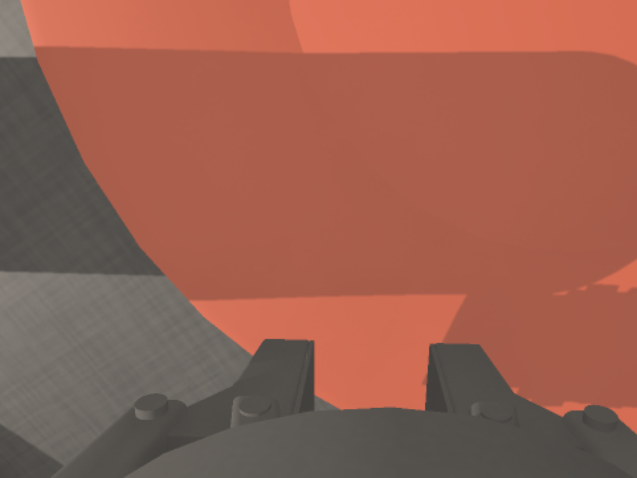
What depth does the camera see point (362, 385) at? 128 mm
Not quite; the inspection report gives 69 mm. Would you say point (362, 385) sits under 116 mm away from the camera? yes
